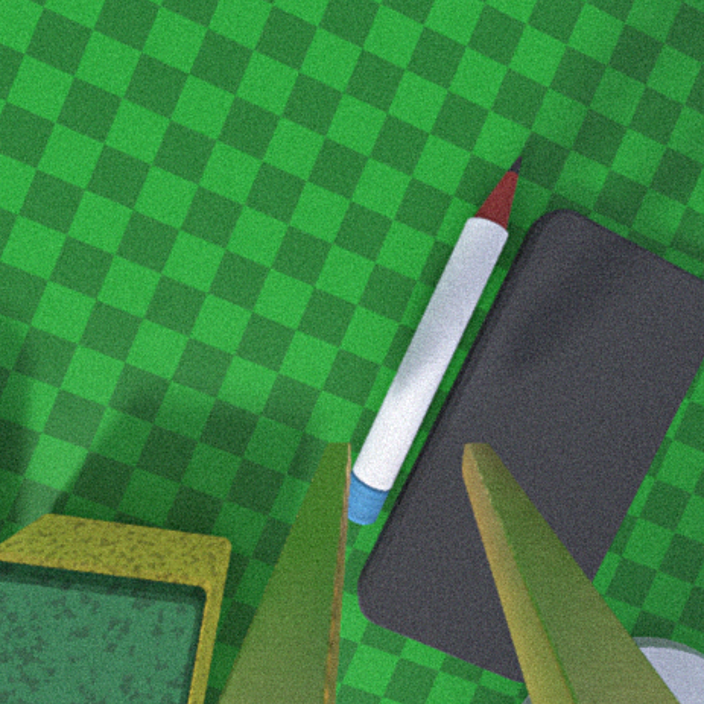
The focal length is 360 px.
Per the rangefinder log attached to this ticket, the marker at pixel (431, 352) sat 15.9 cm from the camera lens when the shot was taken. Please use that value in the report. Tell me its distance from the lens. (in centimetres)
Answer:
15.9 cm from the camera.
